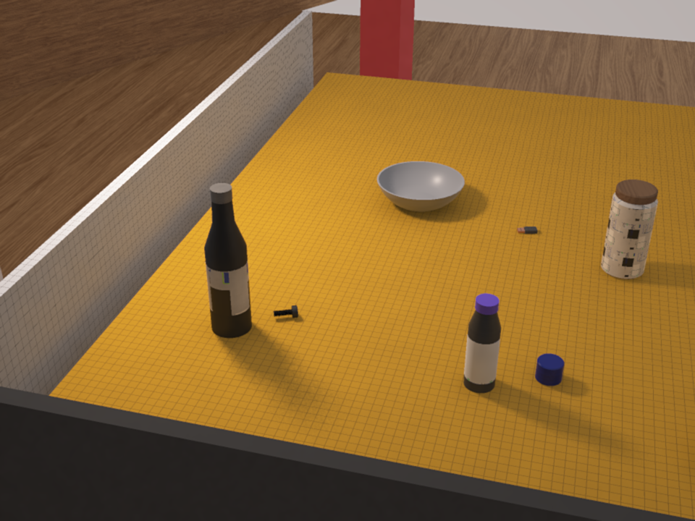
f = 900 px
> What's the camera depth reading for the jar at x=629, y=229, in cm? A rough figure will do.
140 centimetres
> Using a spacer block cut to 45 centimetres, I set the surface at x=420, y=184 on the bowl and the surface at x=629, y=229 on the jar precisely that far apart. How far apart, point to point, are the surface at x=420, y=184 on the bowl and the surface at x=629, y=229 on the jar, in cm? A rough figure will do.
45 centimetres
